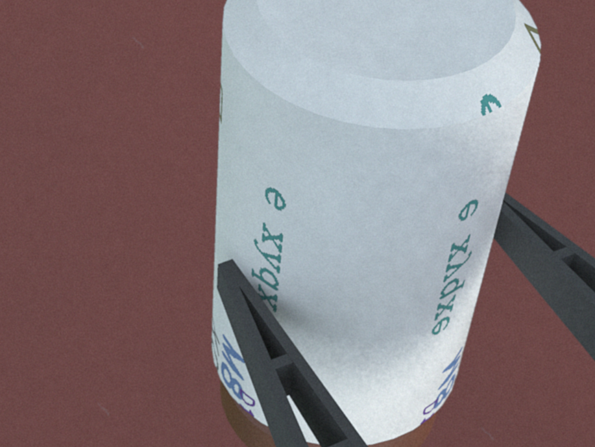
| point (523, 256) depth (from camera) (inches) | 10.6 |
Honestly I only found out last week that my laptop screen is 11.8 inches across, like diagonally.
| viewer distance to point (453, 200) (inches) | 9 |
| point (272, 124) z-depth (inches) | 8.7 |
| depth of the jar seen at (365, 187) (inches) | 8.7 |
